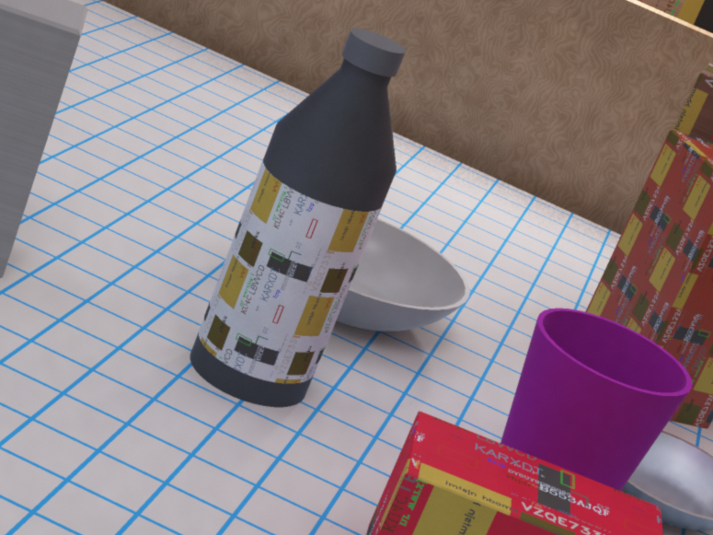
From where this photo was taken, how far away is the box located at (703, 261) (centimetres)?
102
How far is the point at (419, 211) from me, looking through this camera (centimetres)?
127.3
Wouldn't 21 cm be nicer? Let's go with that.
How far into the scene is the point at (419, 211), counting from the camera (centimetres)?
127.3
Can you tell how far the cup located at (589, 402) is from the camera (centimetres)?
82
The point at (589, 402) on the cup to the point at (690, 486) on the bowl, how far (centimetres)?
18.3
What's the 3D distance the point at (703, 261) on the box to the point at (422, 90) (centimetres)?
48.8
